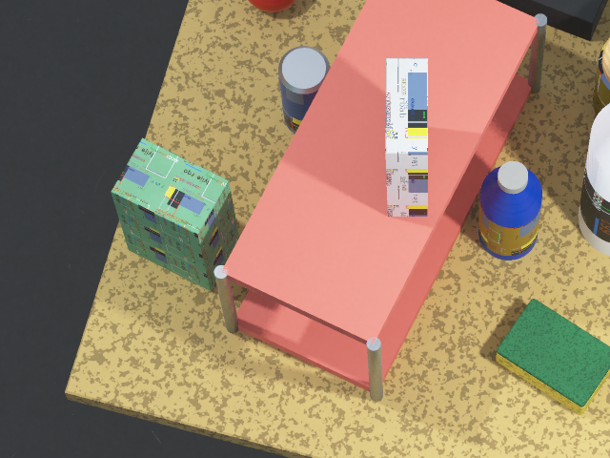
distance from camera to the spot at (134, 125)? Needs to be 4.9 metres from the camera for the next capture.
3.79 metres
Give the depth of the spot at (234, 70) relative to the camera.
3.07 metres
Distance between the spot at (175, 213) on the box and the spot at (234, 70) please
0.29 metres
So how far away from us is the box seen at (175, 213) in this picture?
2.83 metres
